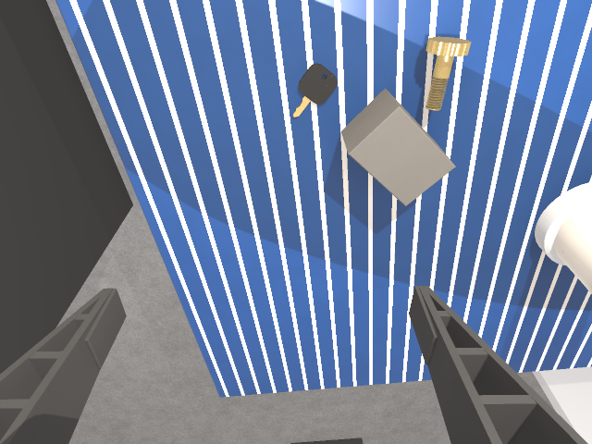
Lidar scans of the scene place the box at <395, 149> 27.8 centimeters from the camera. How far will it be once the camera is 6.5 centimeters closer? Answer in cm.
21.3 centimeters
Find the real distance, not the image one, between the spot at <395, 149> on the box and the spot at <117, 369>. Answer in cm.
roughly 157.8 centimeters
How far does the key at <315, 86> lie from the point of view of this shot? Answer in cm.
roughly 29.4 centimeters
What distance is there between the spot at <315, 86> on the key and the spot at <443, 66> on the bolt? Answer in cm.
roughly 9.3 centimeters
